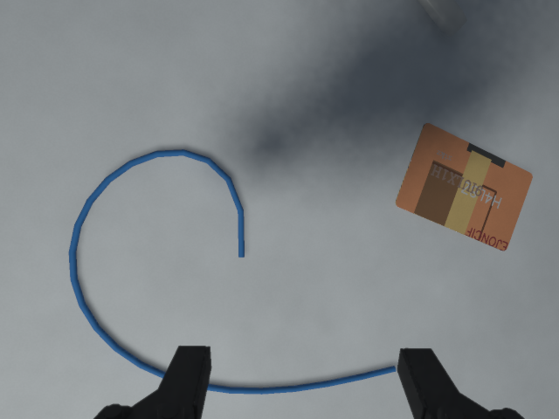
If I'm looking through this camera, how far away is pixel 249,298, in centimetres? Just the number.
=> 23
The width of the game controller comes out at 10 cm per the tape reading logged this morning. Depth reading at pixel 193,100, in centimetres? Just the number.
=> 22
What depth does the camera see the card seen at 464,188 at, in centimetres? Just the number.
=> 26
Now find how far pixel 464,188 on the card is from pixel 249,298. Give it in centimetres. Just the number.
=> 15
